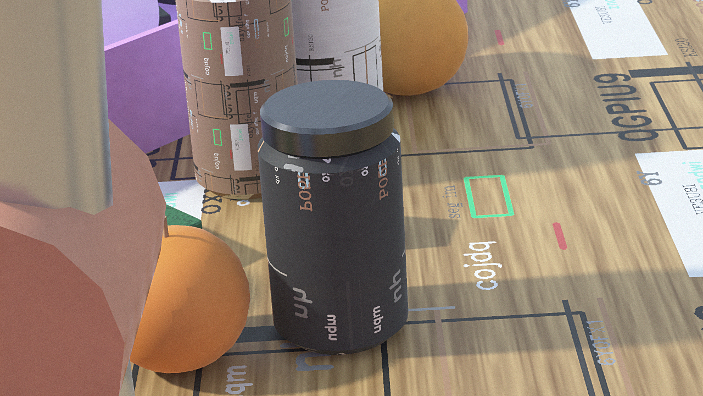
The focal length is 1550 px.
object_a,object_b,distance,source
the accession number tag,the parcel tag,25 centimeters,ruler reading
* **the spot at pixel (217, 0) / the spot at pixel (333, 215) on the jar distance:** 19.3 centimeters
